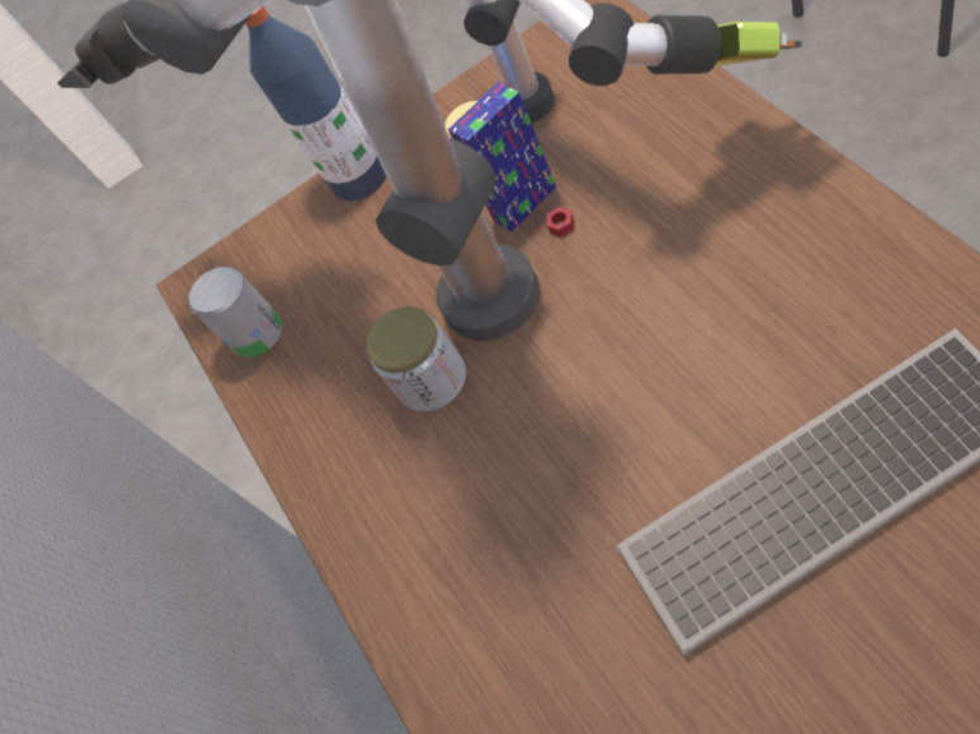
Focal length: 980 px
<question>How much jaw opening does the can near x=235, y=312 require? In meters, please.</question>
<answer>Around 0.07 m</answer>
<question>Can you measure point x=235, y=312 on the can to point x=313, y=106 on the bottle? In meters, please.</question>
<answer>Around 0.28 m</answer>
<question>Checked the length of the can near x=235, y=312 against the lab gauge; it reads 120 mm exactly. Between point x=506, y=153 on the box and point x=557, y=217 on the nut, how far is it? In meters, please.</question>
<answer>Around 0.11 m</answer>
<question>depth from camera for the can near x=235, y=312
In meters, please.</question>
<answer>Around 1.17 m</answer>
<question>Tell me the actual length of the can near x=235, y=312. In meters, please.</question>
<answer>0.12 m</answer>
